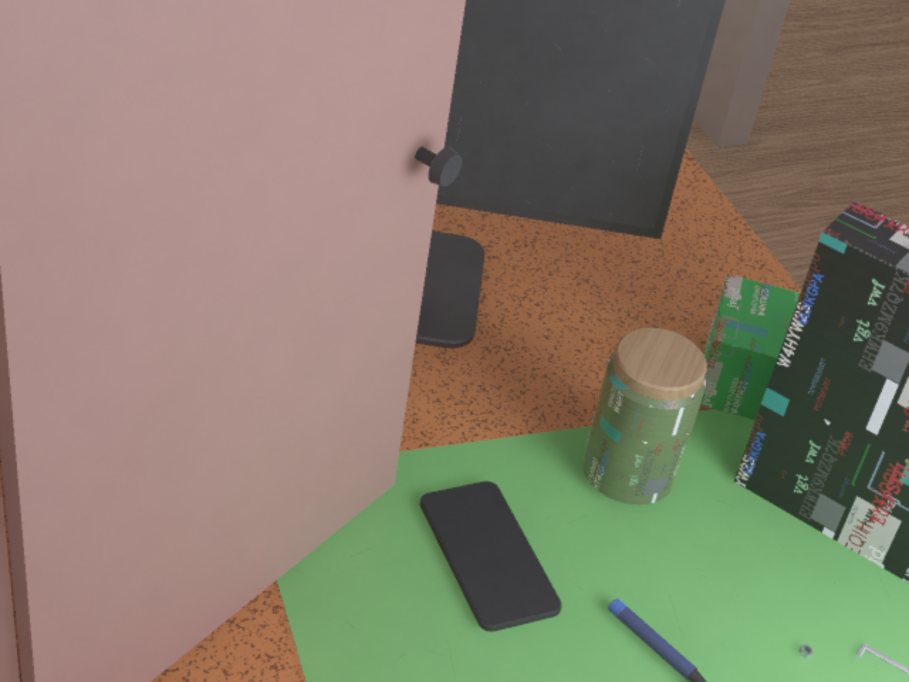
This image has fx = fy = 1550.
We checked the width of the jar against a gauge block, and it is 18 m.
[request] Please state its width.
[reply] That 18 m doesn't fit this picture. I'd estimate 0.08 m.
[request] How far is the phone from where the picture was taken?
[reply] 1.27 m
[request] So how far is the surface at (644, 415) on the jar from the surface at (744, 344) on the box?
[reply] 0.18 m
